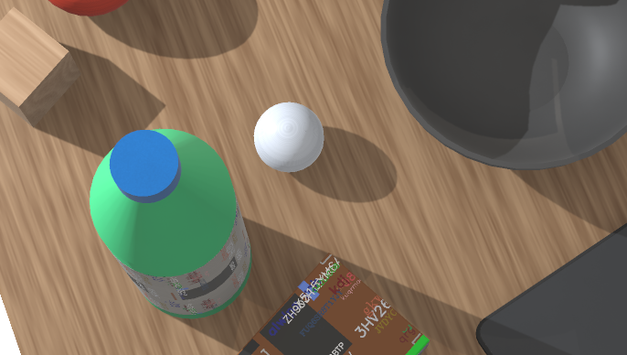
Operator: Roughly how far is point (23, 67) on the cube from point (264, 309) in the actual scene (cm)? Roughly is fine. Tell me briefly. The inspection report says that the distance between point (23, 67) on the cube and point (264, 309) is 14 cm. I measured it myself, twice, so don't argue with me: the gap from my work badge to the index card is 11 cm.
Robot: The answer is 14 cm.
